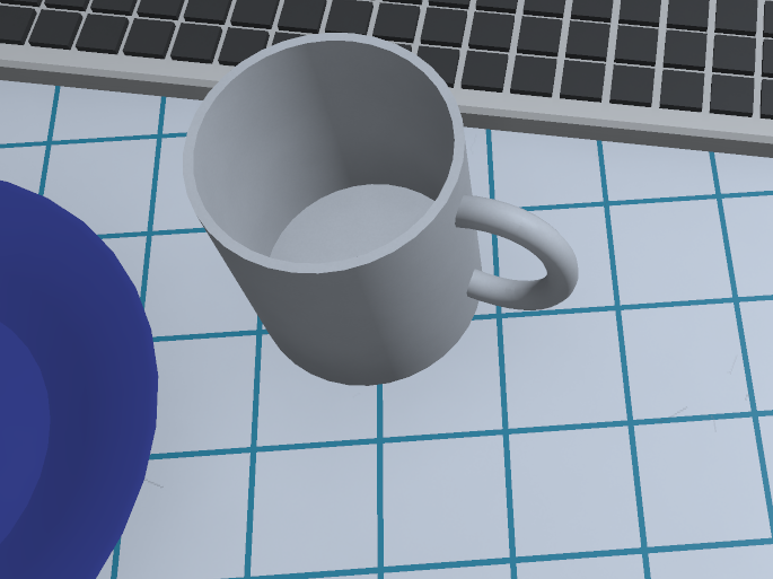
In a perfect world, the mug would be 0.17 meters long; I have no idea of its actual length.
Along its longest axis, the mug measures 0.12 meters.
